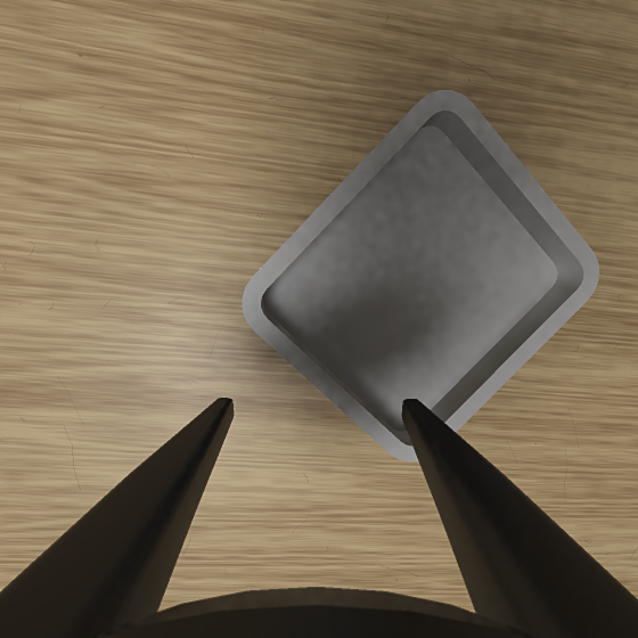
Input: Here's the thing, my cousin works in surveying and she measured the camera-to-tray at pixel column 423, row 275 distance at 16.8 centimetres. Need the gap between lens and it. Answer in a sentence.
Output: The distance from the camera to the tray at pixel column 423, row 275 is 16.8 centimetres.
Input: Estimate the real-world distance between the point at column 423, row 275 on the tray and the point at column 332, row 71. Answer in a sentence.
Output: A string stretched from the point at column 423, row 275 on the tray to the point at column 332, row 71 would measure 10.1 centimetres.
